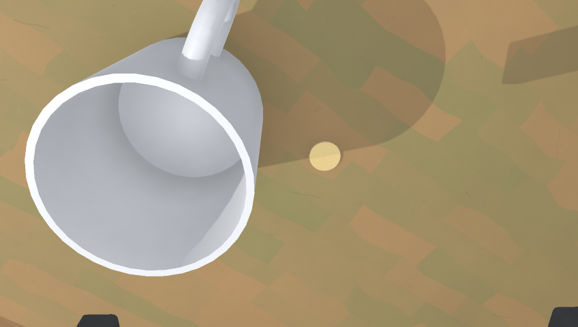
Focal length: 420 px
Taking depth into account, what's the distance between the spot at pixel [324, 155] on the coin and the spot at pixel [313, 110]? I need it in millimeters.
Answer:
28 mm
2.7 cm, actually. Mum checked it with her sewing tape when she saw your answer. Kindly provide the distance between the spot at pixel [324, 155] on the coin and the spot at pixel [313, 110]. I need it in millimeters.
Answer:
27 mm
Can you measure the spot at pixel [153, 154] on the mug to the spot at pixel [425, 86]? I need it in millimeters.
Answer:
154 mm
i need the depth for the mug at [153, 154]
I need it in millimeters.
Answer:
236 mm
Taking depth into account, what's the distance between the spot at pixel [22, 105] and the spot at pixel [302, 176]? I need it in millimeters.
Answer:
157 mm
